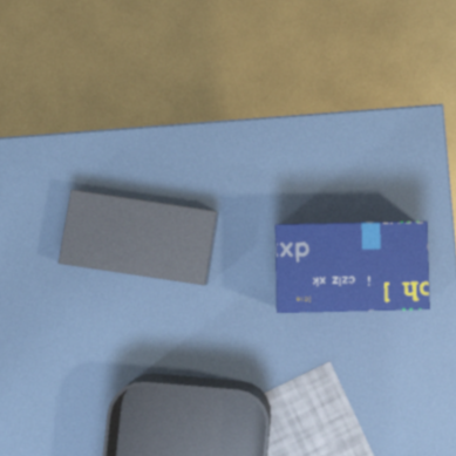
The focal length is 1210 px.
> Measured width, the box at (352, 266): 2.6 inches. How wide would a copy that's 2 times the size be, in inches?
5.2
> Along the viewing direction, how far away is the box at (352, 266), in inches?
36
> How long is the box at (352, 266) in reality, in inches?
4.5
